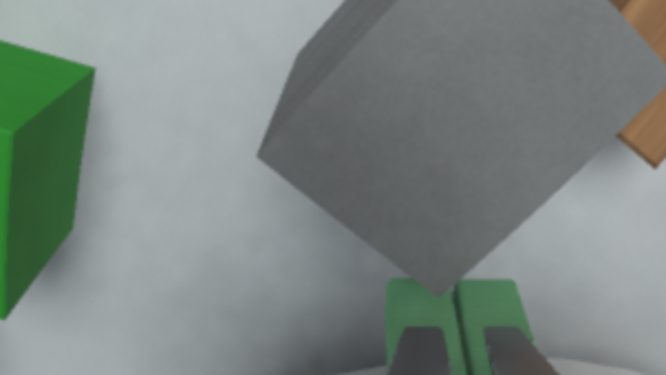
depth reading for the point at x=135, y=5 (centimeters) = 13.6
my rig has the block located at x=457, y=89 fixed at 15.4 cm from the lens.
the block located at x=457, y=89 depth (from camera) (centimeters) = 15.4
